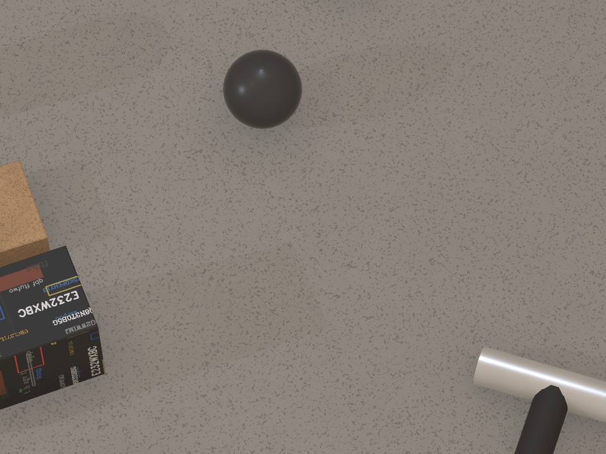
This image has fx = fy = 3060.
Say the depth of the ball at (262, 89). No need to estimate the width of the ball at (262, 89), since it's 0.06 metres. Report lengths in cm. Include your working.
Actual size ≈ 6.0 cm (from the question)
Opposite edges: (227, 71), (297, 106)
Apparent size = √((297 − 227)² + (106 − 71)²) = 78 px
Depth = focal length × actual size ÷ apparent size = 3060 × 6.0 ÷ 78 = 235.4 cm
